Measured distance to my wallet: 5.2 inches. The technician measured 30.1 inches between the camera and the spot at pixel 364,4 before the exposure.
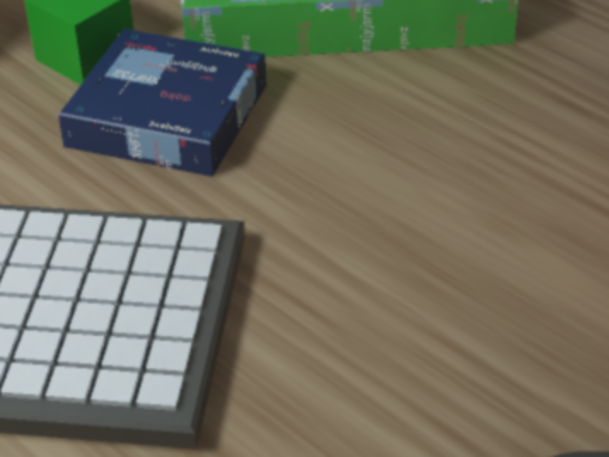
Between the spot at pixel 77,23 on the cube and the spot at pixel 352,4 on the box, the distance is 6.2 inches.
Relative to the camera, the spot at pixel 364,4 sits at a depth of 30.1 inches.
